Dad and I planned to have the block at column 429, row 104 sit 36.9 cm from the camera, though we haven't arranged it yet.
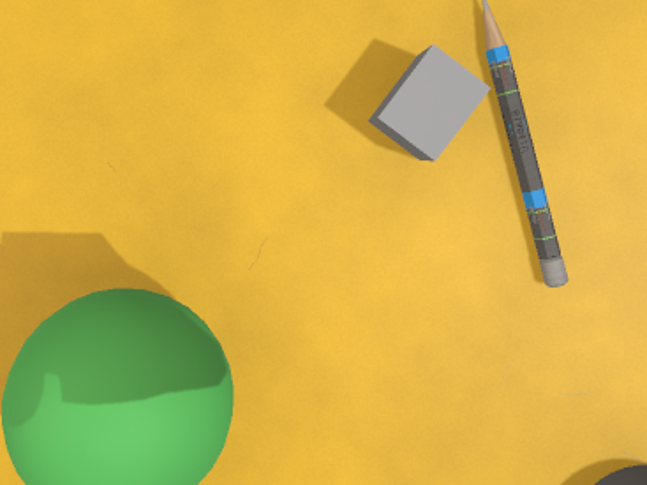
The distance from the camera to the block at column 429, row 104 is 21.1 cm.
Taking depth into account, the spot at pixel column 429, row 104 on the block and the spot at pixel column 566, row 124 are 5.9 cm apart.
